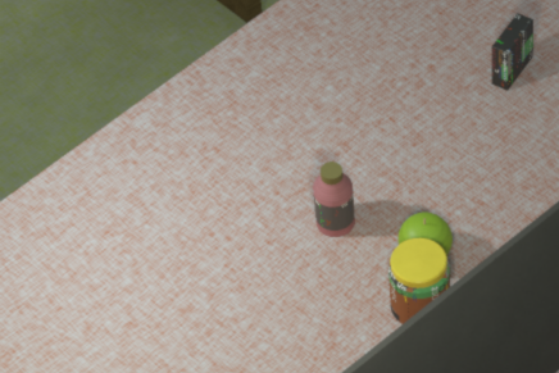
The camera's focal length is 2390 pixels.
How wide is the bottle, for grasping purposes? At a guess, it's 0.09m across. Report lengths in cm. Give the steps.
Distance from the camera ≈ 323.8 cm
Endpoints: (314, 201), (353, 197)
Span in the image = √((353 - 314)² + (201 - 197)²) = 39 px
Actual span = distance from the camera × span in the image / focal length = 323.8 × 39 / 2390 = 5.3 cm
